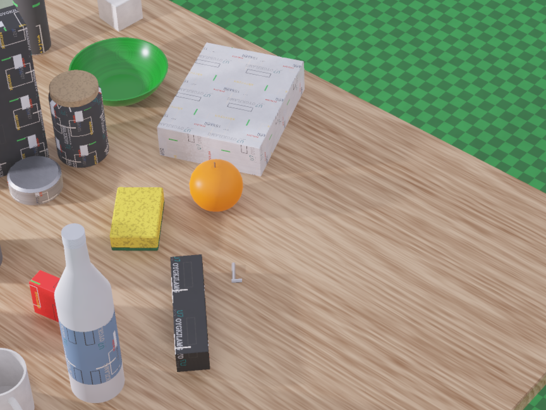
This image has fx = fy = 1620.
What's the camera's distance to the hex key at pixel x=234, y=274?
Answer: 2.43 meters.
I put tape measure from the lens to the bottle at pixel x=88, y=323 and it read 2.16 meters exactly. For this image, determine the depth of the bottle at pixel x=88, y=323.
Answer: 2.16 meters.
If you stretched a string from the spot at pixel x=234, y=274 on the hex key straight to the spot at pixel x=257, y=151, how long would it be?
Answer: 0.23 meters.
